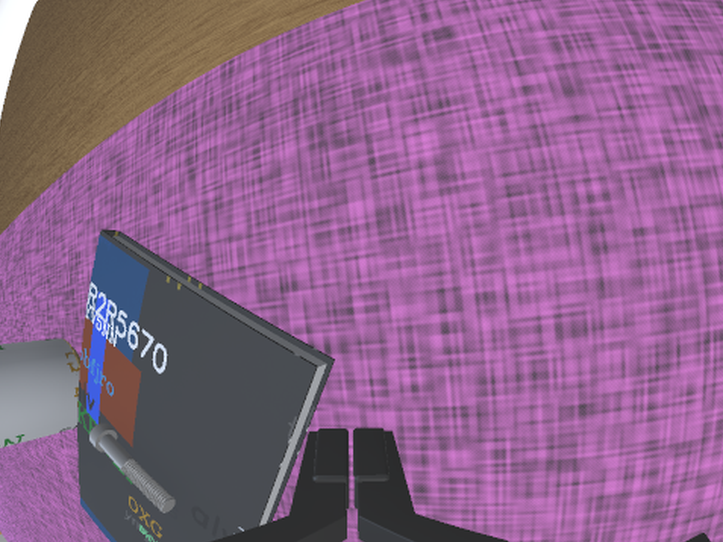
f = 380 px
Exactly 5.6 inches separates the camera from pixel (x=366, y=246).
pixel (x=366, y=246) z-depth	5.6 inches
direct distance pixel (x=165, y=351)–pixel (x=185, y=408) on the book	1.1 inches
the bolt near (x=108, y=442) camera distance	6.8 inches
